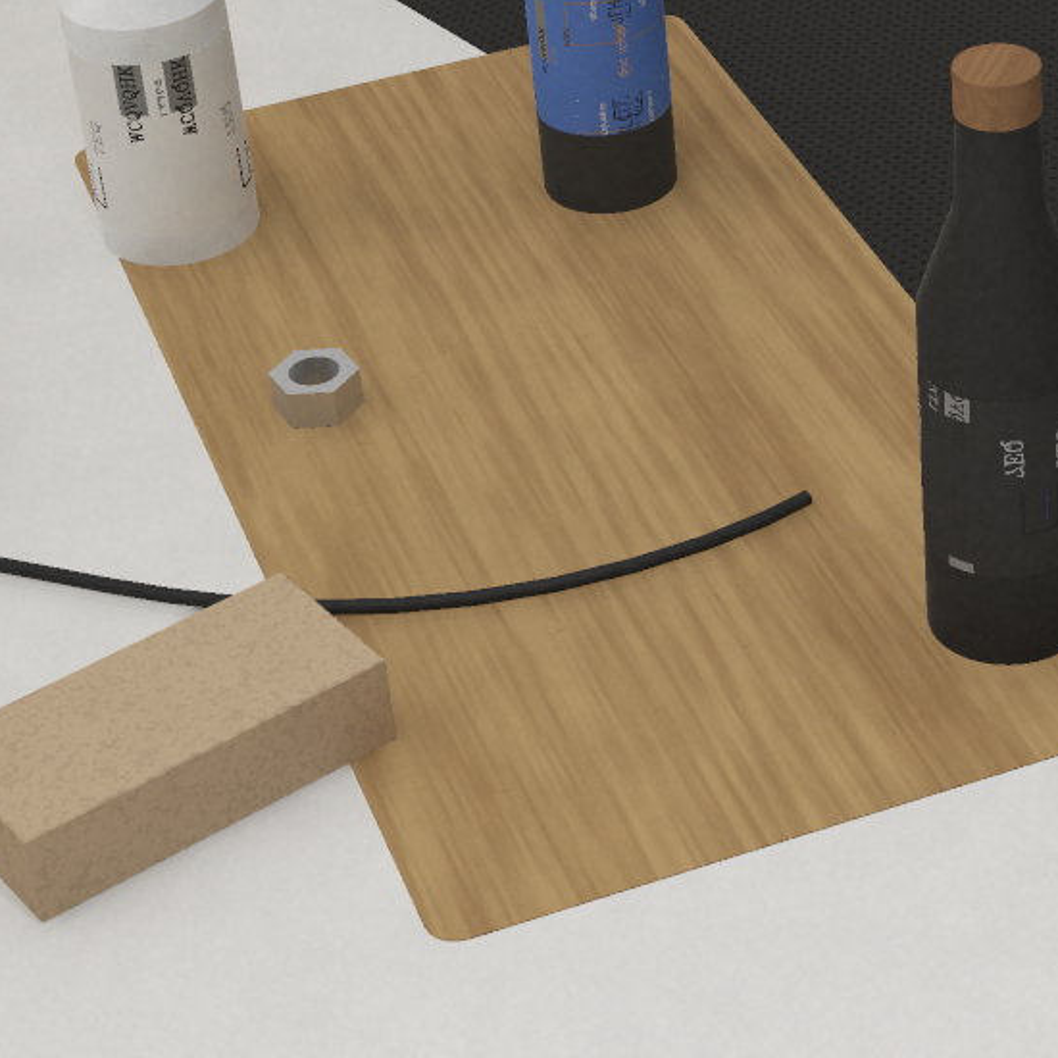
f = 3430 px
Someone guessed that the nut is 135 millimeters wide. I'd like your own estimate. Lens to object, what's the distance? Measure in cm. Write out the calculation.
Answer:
Actual size ≈ 3.5 cm
Edges: (272, 390), (360, 385)
Apparent size = √((360 − 272)² + (390 − 385)²) = 88 px
Depth = focal length × actual size ÷ apparent size = 3430 × 3.5 ÷ 88 = 136.4 cm
